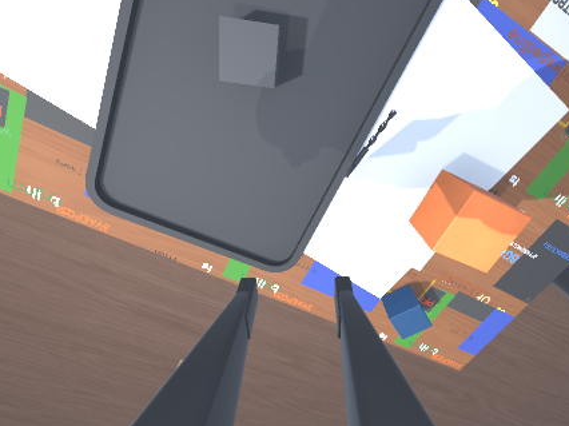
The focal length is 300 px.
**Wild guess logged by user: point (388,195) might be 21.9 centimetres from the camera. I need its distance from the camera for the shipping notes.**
23.6 centimetres

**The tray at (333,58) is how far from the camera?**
19.5 centimetres

